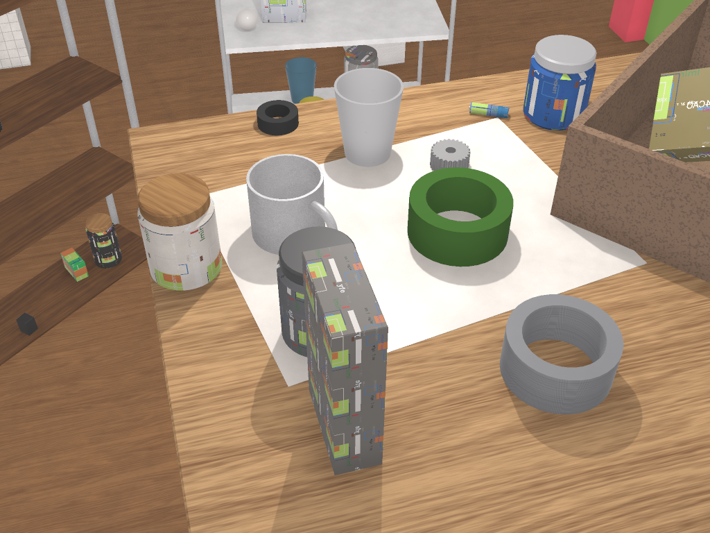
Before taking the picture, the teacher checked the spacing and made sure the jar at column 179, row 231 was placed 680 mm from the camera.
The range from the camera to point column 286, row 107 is 911 mm.
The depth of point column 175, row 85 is 2429 mm.
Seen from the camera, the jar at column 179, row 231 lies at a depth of 680 mm.
